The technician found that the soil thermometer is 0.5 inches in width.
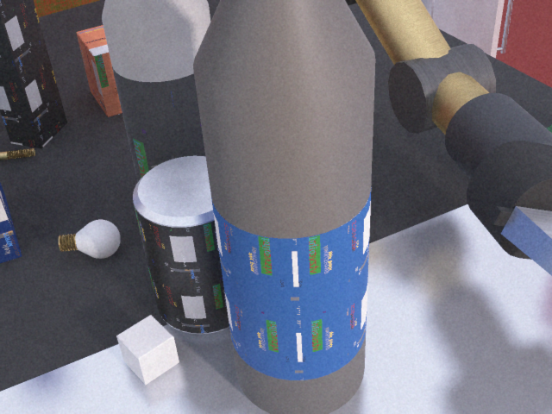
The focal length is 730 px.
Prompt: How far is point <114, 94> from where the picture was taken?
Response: about 29.6 inches

